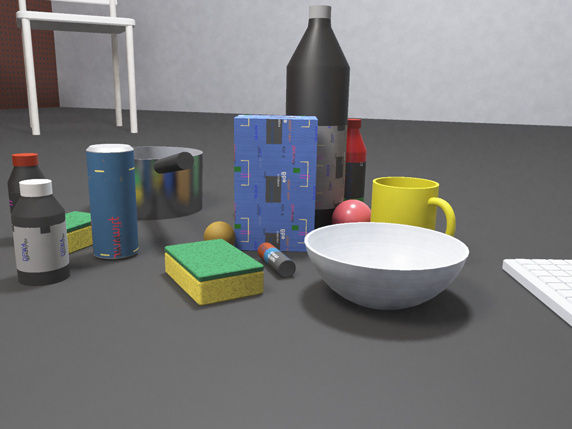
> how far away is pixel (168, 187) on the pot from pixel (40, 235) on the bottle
0.293 m
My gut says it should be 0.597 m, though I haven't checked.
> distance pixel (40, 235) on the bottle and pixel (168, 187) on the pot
0.293 m
